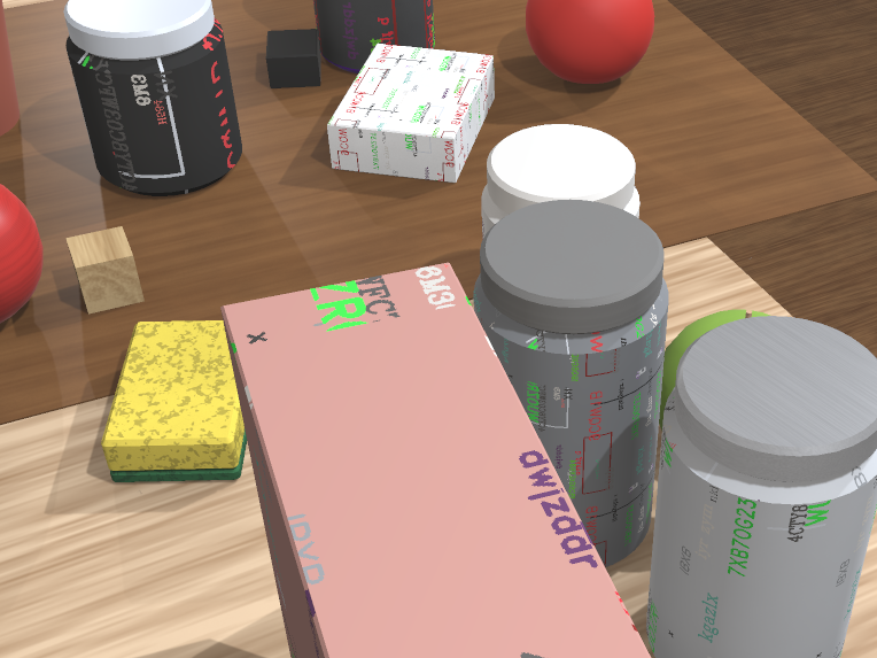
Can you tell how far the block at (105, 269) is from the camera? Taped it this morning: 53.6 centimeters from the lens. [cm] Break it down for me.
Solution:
Distance from the camera ≈ 53.6 cm (from the question)
No estimate is needed, so the answer is 53.6 cm.
